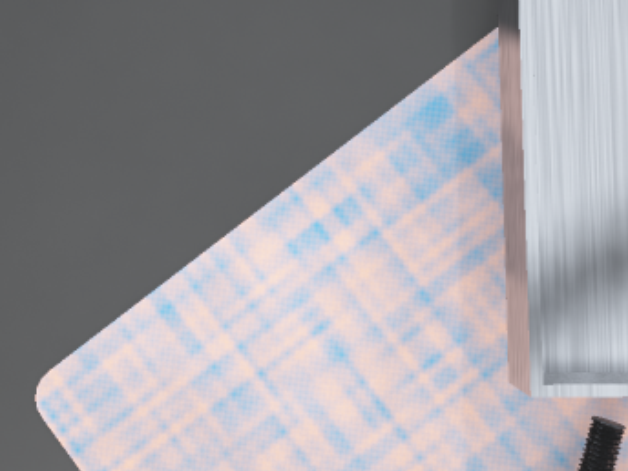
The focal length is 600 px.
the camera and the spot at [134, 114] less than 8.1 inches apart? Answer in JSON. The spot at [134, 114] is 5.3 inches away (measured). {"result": true}
